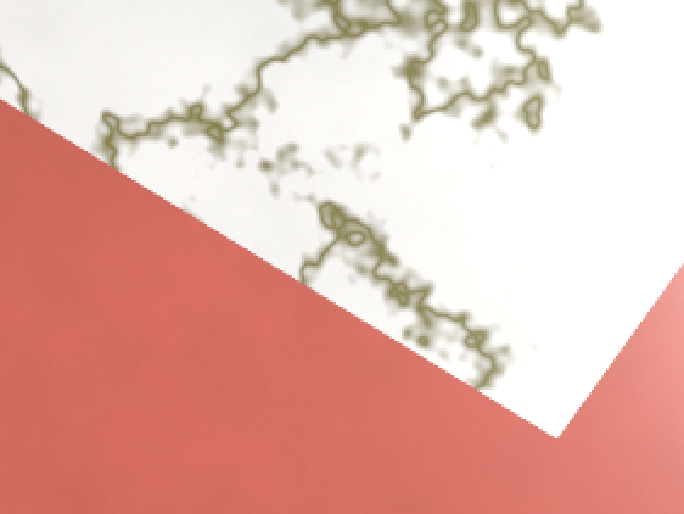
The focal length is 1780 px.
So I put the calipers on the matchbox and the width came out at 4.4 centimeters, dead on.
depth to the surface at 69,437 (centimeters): 52.7
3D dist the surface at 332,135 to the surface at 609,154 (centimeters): 7.3
